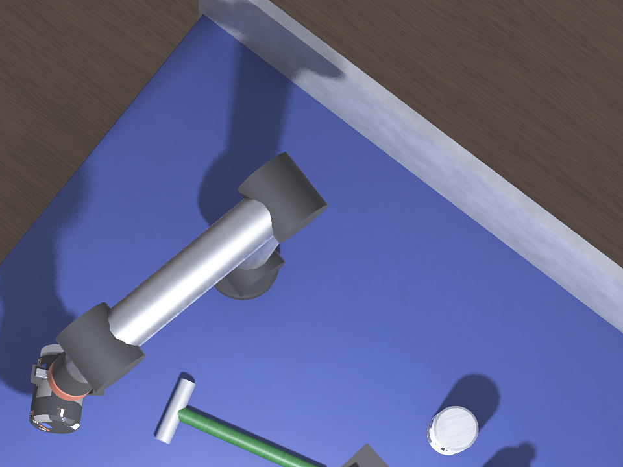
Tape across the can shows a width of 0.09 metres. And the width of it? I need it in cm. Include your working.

True size ≈ 9.0 cm (from the question)
So the width is 9.0 cm.
